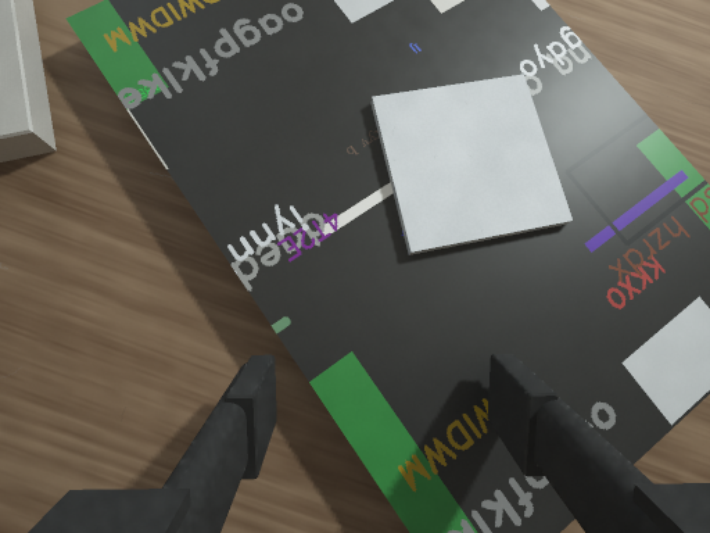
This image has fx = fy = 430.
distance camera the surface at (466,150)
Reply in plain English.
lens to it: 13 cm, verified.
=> The surface at (466,150) has a depth from the camera of 13 cm.
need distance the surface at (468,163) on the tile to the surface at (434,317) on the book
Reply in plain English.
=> The vector from the surface at (468,163) on the tile to the surface at (434,317) on the book has a length of 4.8 cm.
